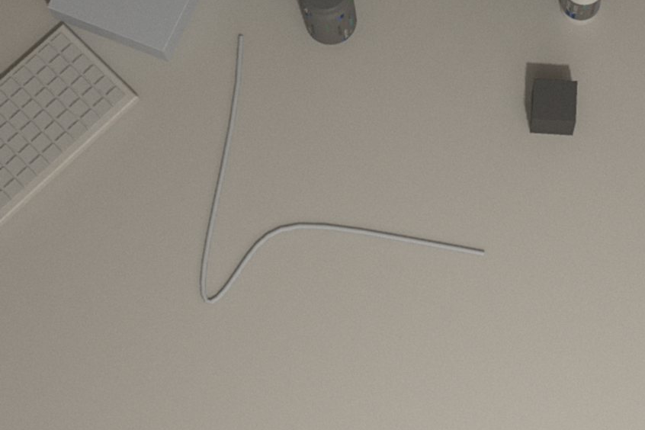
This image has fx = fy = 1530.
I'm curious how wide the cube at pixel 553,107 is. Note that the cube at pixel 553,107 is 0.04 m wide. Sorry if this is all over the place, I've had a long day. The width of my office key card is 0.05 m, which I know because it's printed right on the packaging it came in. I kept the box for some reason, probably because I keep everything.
0.04 m
